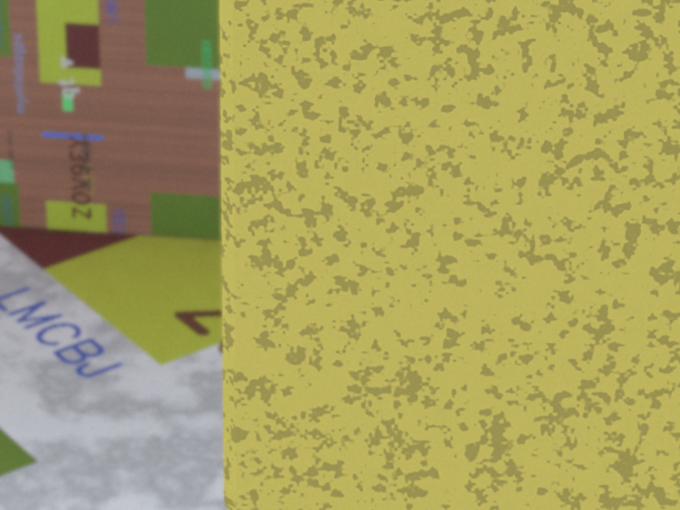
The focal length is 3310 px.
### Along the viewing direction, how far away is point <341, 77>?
Somewhere near 46.5 cm.

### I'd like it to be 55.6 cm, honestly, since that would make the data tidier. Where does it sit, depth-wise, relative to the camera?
I'd estimate 46.5 cm.

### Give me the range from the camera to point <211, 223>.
About 98.4 cm.

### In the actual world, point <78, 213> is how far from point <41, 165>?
1.9 cm

